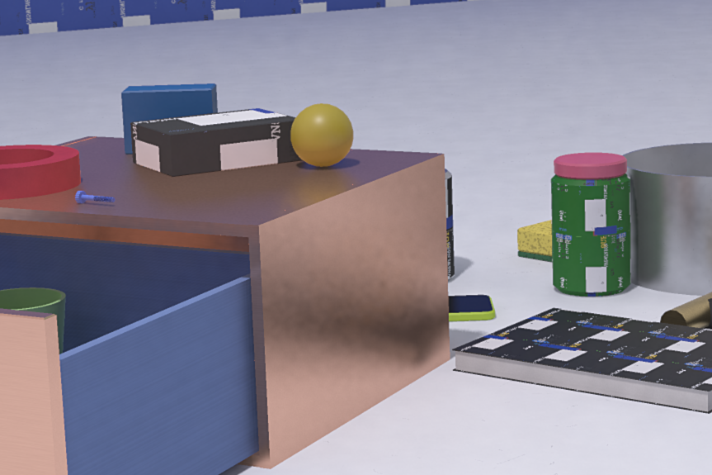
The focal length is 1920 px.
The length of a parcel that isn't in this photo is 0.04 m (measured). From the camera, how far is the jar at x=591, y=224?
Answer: 1.81 m.
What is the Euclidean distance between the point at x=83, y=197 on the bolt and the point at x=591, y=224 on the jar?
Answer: 0.57 m
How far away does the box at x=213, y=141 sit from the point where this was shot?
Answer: Approximately 1.55 m.
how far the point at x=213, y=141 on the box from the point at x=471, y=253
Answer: It comes to 0.55 m.
